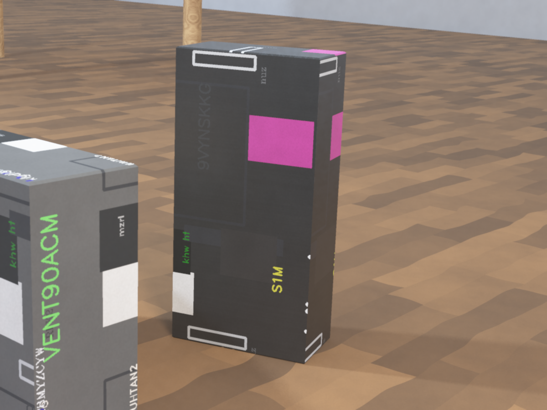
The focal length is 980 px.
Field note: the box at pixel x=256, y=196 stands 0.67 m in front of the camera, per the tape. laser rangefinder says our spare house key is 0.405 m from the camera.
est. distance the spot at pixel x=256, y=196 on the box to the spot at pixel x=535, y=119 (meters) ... 1.223
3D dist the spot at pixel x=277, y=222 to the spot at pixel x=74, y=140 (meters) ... 0.823
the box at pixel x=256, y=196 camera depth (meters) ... 0.67
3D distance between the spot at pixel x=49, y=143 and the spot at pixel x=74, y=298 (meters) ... 0.075
